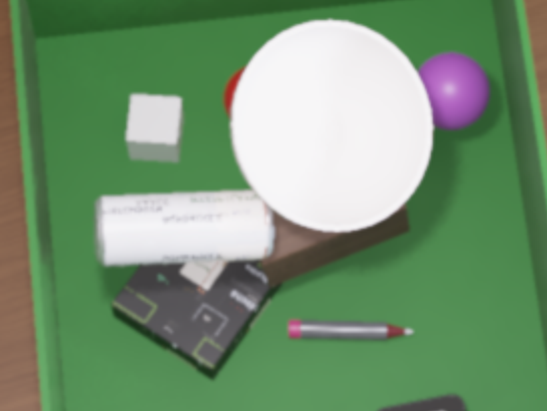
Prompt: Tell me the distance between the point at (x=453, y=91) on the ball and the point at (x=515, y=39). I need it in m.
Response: About 0.07 m

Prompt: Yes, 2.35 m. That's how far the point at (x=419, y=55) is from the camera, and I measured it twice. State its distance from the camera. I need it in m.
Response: 2.35 m

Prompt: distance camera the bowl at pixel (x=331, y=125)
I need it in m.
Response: About 2.2 m

